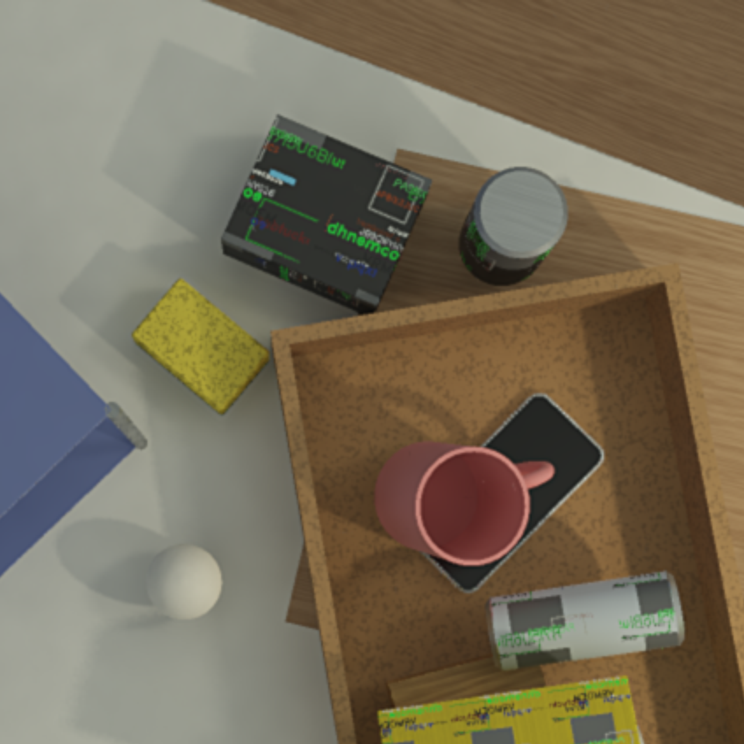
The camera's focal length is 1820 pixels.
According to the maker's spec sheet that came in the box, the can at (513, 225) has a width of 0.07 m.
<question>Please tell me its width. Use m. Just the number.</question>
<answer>0.07</answer>
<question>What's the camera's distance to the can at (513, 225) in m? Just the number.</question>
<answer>1.43</answer>
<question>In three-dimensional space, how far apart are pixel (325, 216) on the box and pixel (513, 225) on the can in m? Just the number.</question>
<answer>0.16</answer>
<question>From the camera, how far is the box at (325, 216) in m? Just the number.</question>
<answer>1.51</answer>
